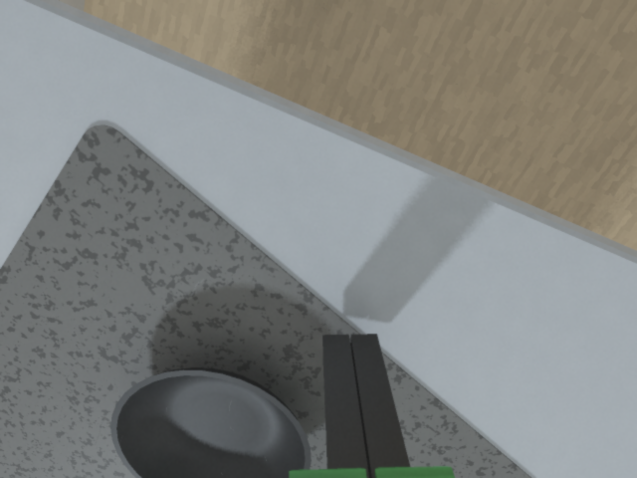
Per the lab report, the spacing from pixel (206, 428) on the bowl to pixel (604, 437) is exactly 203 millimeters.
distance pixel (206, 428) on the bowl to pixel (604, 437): 203 millimeters
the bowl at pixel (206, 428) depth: 199 millimeters
